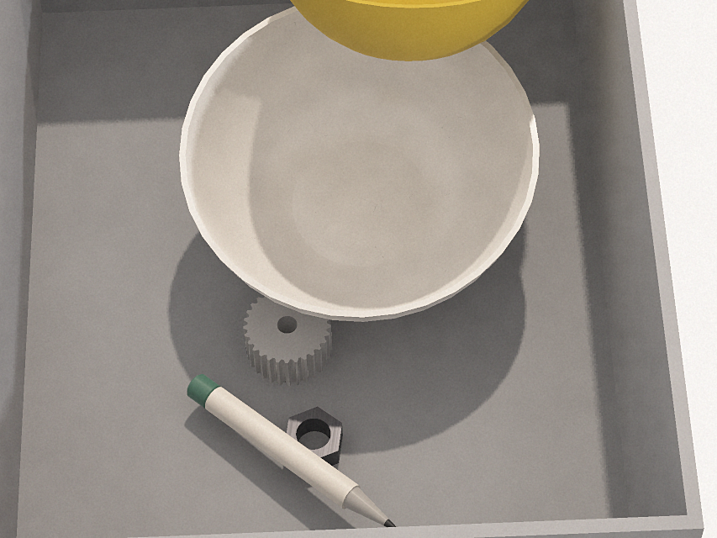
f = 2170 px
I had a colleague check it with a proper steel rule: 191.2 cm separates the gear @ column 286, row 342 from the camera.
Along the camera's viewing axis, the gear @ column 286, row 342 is 191.2 cm out.
